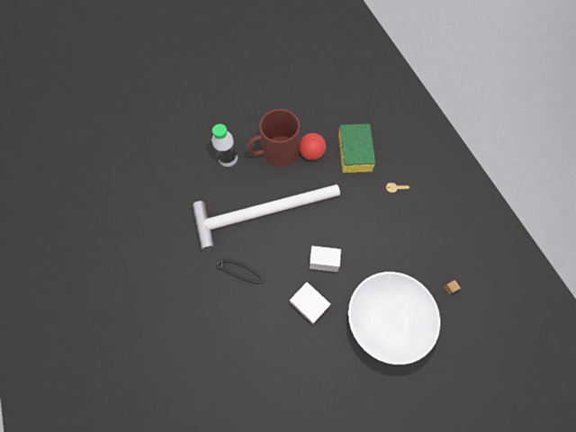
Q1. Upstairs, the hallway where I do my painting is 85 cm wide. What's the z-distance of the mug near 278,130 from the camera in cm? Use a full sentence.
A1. Seen from the camera, the mug near 278,130 lies at a depth of 93.7 cm.

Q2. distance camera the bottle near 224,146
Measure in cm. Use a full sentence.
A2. The distance from the camera to the bottle near 224,146 is 85.6 cm.

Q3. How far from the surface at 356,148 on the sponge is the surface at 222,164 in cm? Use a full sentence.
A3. Measured in 3D, the distance from the surface at 356,148 on the sponge to the surface at 222,164 is 31.9 cm.

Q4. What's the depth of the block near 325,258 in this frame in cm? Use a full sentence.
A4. The block near 325,258 has a depth from the camera of 79.1 cm.

